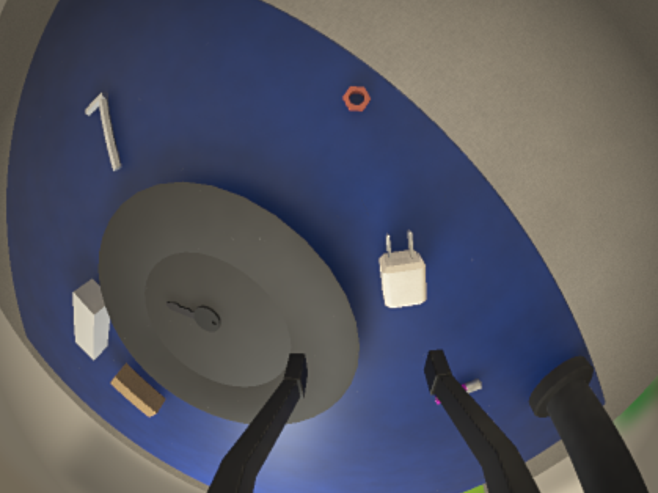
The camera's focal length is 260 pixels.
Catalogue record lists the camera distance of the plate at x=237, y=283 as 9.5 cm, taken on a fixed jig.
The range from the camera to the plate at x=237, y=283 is 9.5 cm.
